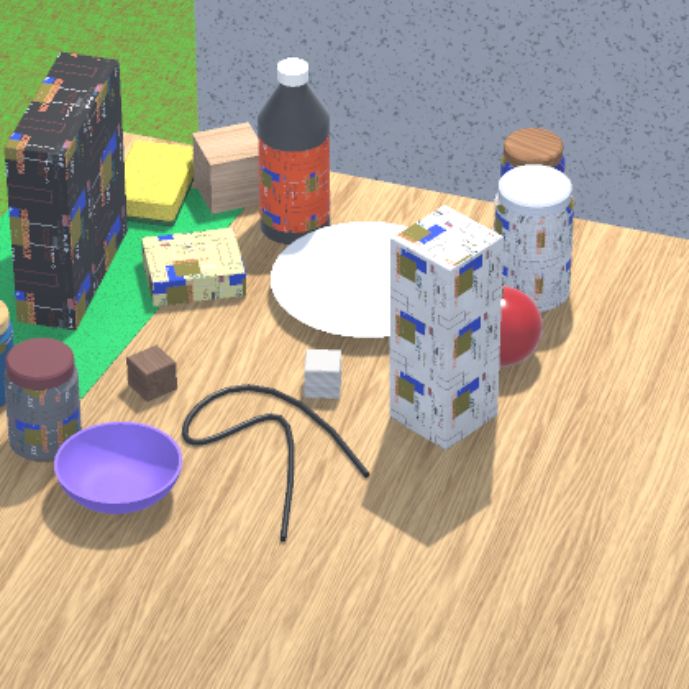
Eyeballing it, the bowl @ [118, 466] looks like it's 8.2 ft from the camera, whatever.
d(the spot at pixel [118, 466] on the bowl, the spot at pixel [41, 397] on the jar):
0.3 ft
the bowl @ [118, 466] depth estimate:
9.8 ft
